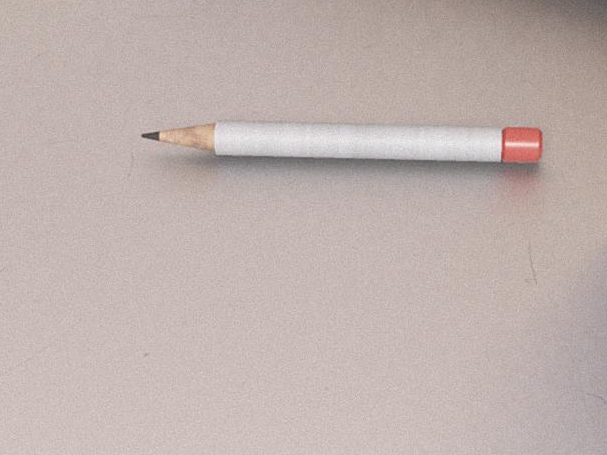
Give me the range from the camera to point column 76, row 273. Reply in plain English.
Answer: Somewhere near 30.9 cm.
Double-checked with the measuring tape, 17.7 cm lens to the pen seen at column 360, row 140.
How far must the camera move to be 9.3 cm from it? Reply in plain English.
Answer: That would be 8.4 cm.
